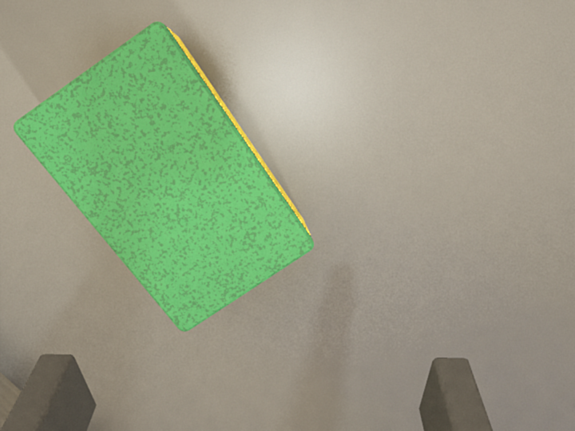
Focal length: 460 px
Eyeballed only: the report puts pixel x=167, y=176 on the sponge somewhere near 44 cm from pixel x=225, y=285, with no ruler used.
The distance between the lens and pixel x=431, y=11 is 16.9 cm.
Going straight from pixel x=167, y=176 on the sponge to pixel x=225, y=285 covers 4.1 cm.
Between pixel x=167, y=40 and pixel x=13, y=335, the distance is 13.5 cm.
